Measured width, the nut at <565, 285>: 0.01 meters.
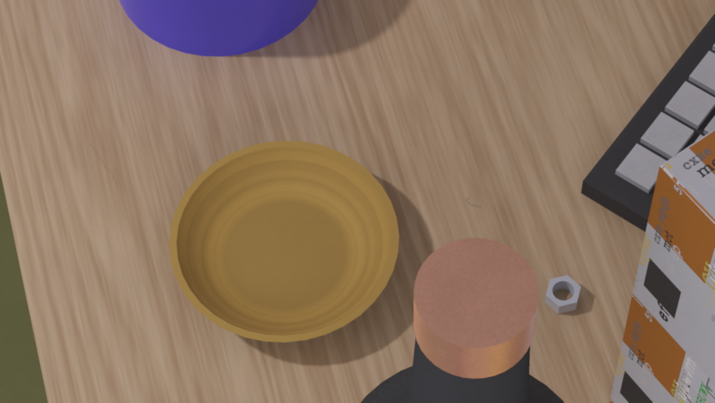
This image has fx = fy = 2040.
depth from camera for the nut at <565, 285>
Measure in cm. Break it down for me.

Physical size ≈ 1.0 cm, as given
Opposite edges: (547, 290), (578, 298)
Apparent size = √((578 − 547)² + (298 − 290)²) = 32 px
Distance = focal length × physical size ÷ apparent size = 2040 × 1.0 ÷ 32 = 63.8 cm
